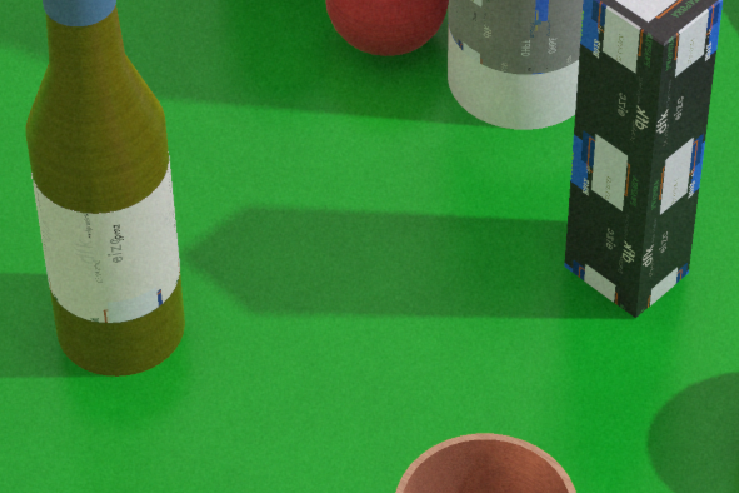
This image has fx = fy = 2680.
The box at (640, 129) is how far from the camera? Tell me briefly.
Its depth is about 1.167 m.
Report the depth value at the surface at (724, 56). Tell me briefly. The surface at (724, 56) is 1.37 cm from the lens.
Roughly 1.37 m. The 1.37 cm figure must have the wrong number or unit.
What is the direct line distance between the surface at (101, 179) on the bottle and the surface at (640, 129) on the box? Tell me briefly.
Somewhere around 0.235 m.
